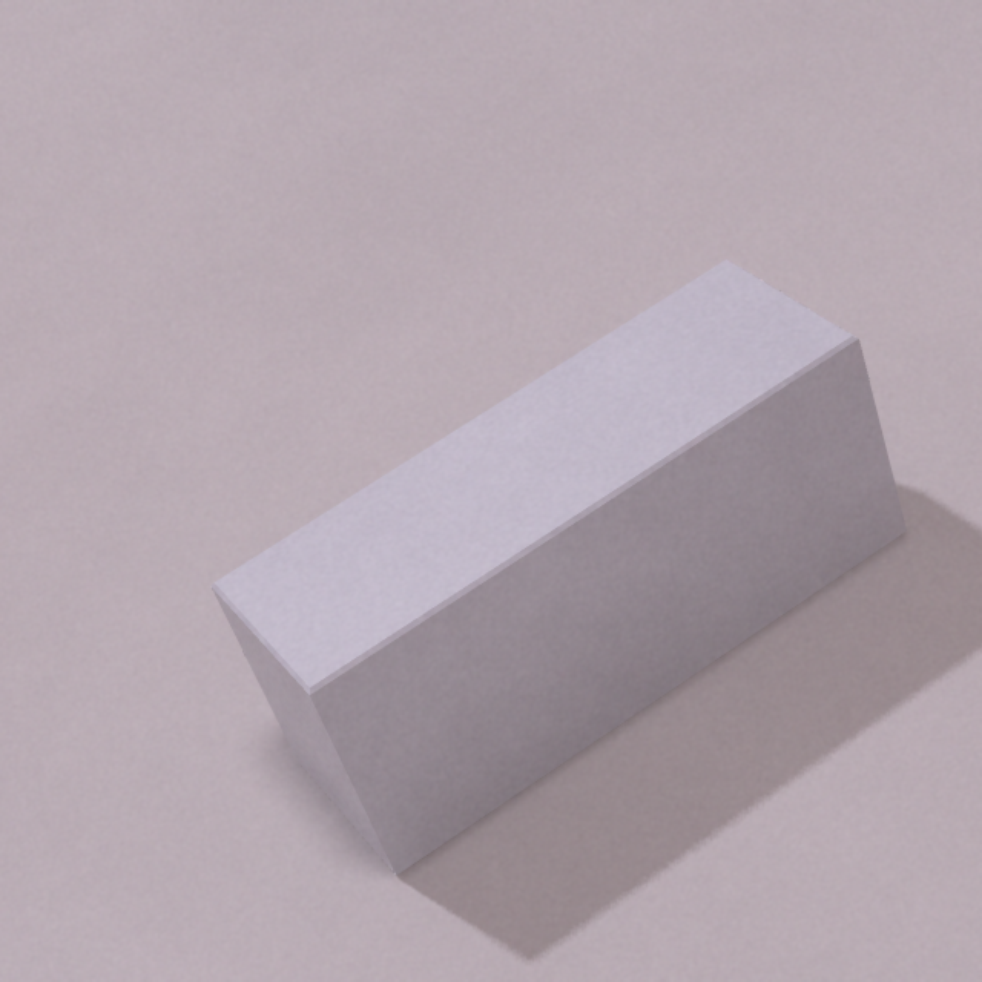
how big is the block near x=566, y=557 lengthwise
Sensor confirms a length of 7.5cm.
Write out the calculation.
Actual size = 7.5 cm (as stated)
There's nothing to calculate: the length is 7.5 cm.
